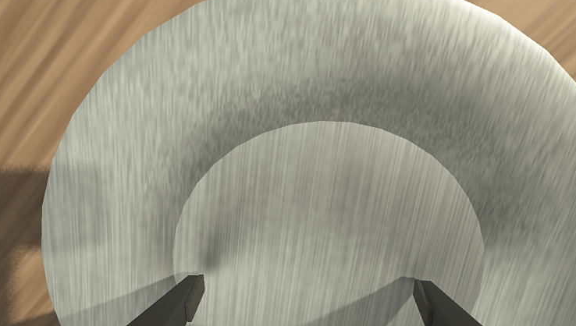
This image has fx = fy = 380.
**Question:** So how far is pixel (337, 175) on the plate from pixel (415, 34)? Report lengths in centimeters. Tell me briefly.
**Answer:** A string stretched from pixel (337, 175) on the plate to pixel (415, 34) would measure 5.7 centimeters.

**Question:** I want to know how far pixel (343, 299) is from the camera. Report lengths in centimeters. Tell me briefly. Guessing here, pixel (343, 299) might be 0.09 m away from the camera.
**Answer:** In camera coordinates, pixel (343, 299) has a depth of 16.2 centimeters.

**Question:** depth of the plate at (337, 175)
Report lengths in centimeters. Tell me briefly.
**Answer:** In camera coordinates, the plate at (337, 175) has a depth of 14.6 centimeters.

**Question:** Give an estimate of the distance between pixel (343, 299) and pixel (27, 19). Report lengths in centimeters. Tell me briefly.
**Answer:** The 3D distance between pixel (343, 299) and pixel (27, 19) comes to 16.3 centimeters.

